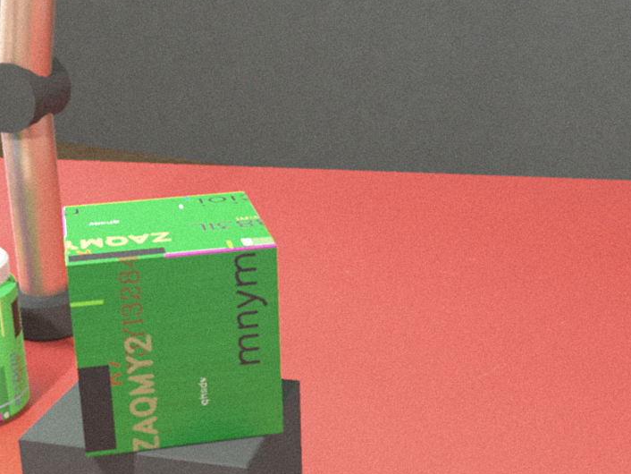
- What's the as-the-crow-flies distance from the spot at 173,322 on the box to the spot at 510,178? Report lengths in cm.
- The 3D distance between the spot at 173,322 on the box and the spot at 510,178 comes to 92.8 centimetres.
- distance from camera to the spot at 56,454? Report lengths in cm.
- The depth of the spot at 56,454 is 44.4 centimetres.
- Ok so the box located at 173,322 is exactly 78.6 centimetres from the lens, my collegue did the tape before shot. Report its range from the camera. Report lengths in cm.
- The depth of the box located at 173,322 is 78.6 centimetres.
